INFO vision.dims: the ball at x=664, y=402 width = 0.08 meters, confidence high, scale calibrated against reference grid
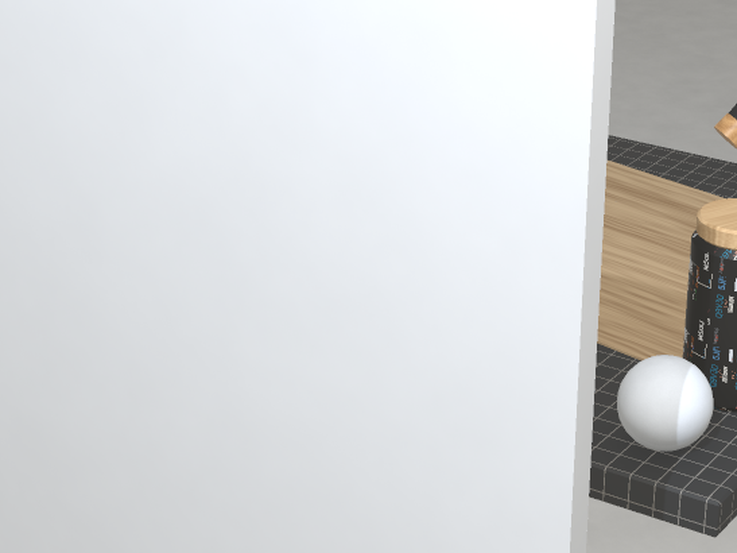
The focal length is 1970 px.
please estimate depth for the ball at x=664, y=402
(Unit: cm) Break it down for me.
Real size = 8.0 cm (given)
Edge pixels: (617, 403), (713, 403)
Size in the image = 713 - 617 = 96 px
Depth = focal length × real size / size in the image = 1970 × 8.0 / 96 = 164.2 cm
